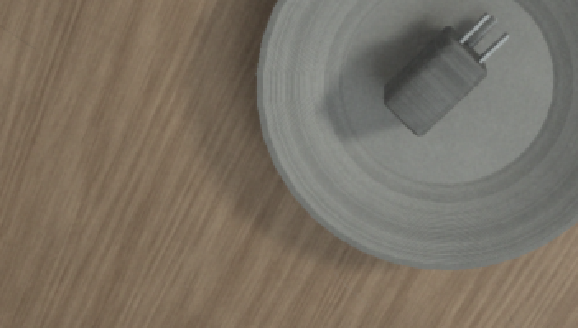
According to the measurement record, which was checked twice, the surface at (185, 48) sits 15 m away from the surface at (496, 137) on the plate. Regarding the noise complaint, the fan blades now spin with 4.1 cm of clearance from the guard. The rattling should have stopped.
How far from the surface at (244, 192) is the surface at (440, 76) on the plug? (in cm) 12.3 cm
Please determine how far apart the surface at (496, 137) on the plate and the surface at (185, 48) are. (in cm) About 15.4 cm, going by the photo. Is 15 m a typo?
